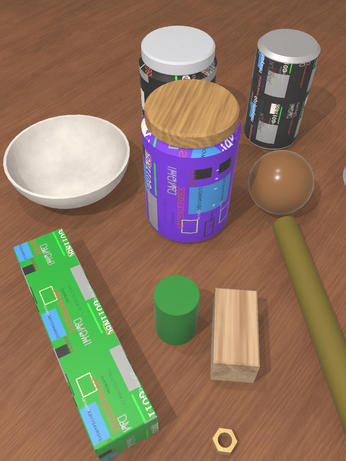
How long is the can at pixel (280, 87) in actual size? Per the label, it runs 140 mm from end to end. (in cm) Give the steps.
Real span ~ 14.0 cm (as stated)
Answer: 14.0 cm
